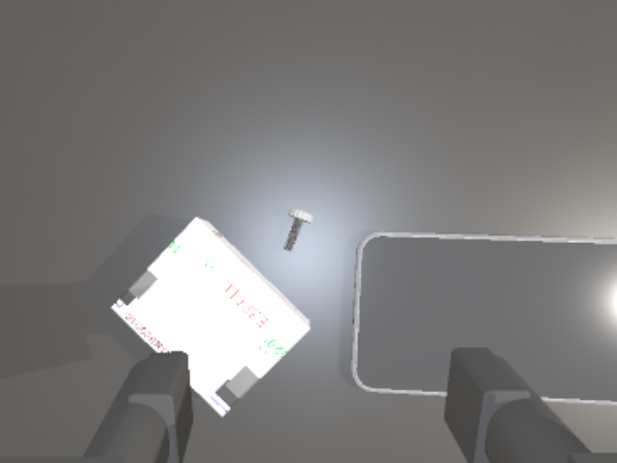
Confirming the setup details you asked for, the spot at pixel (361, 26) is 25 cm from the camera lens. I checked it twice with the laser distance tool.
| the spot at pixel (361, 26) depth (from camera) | 25 cm. |
